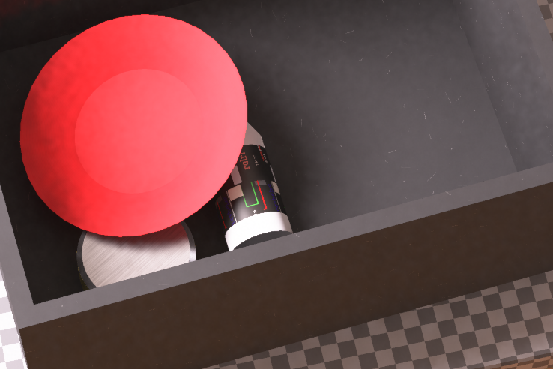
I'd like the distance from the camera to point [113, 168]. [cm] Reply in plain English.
Around 170 centimetres.
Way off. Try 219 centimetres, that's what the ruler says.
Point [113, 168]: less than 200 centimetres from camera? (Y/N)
N.
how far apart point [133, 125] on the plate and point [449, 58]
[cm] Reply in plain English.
33 centimetres
